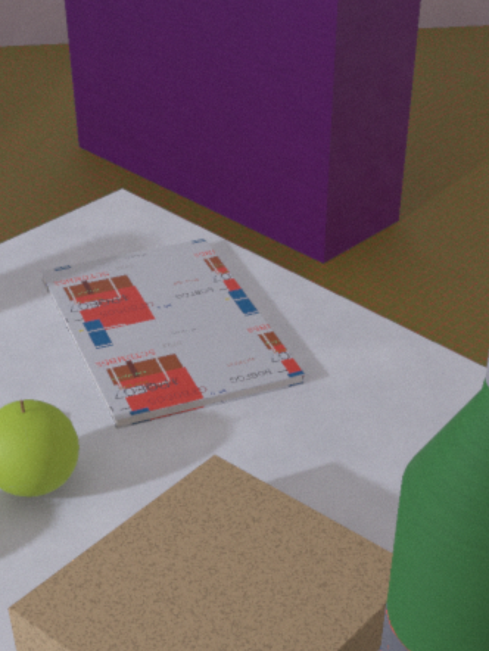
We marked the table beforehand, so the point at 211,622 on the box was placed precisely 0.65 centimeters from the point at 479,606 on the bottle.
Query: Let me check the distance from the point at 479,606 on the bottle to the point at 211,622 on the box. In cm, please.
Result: Roughly 24.4 centimeters. The 0.65 centimeters figure must have the wrong number or unit.
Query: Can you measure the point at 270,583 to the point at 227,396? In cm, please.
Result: 25.1 centimeters or so.
